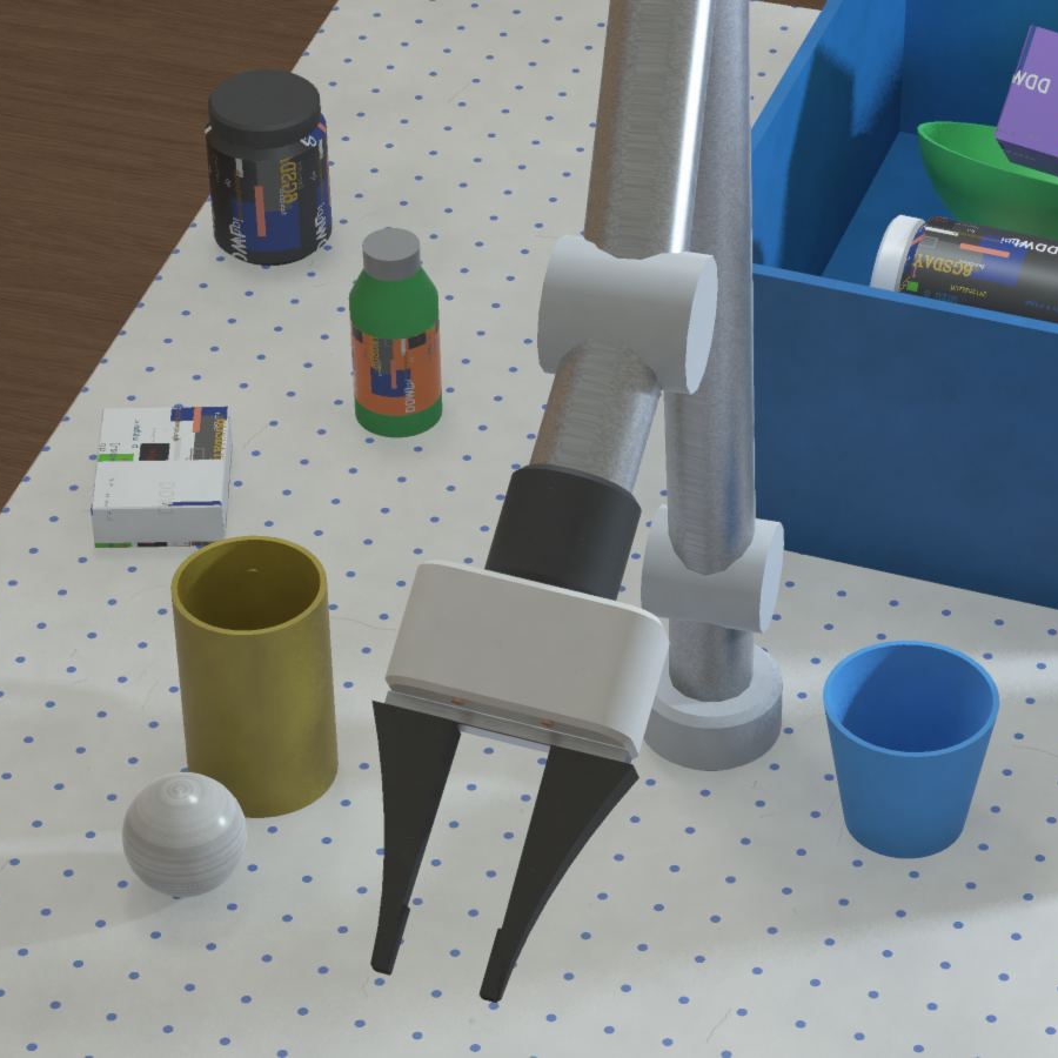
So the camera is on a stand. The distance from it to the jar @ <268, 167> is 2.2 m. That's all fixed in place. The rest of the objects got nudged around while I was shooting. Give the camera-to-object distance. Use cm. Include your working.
Depth ≈ 220.0 cm (given)
So the depth is 220.0 cm.
